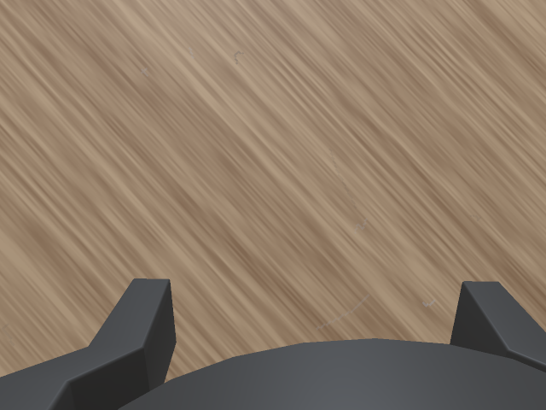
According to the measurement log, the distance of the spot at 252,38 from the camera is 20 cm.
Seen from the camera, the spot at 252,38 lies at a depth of 20 cm.
